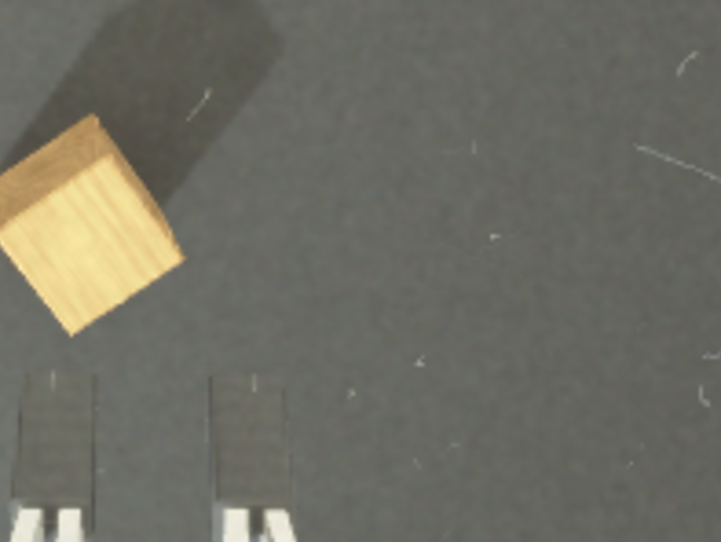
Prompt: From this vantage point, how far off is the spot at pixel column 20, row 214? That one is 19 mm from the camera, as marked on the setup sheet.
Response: About 19 cm, going by the photo. Is 19 mm a typo?

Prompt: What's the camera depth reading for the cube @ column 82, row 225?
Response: The depth is 19.4 cm.

